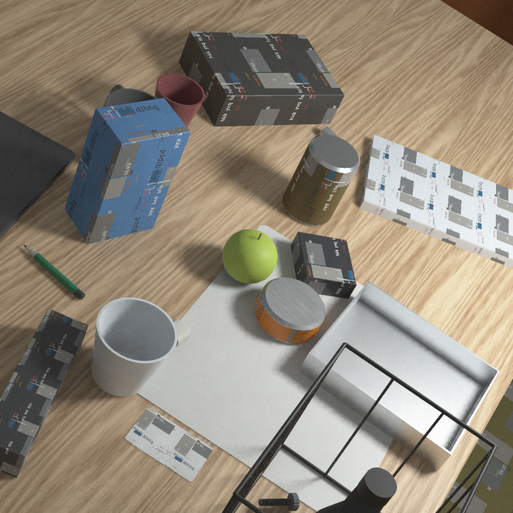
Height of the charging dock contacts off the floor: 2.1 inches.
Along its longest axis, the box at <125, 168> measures 7.2 inches.
